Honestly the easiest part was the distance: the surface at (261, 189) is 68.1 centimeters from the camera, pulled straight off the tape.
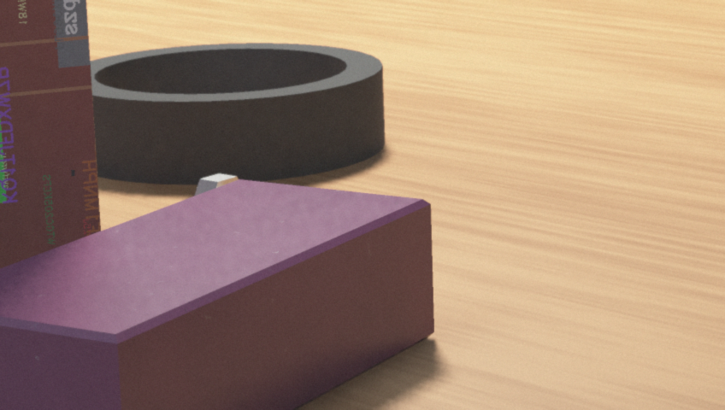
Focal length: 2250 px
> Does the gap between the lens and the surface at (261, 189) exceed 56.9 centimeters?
yes
